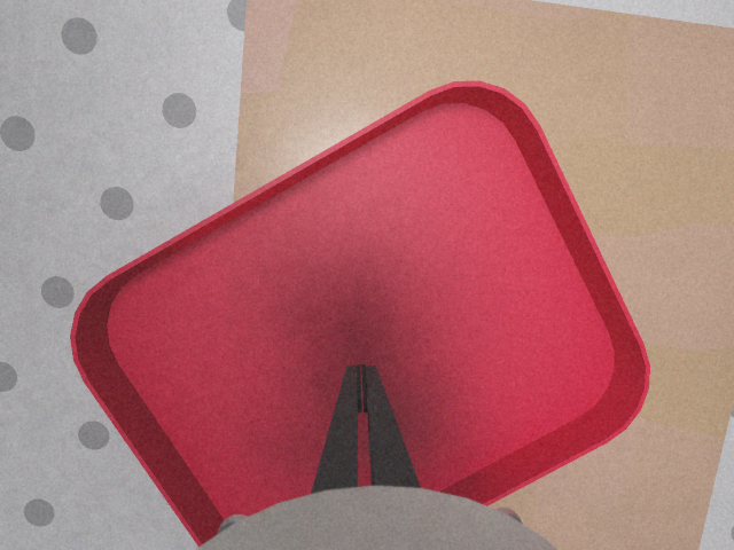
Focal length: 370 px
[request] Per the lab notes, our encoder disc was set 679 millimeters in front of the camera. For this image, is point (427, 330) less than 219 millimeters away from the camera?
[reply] Yes
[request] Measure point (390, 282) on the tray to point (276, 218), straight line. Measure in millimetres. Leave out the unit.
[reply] 64
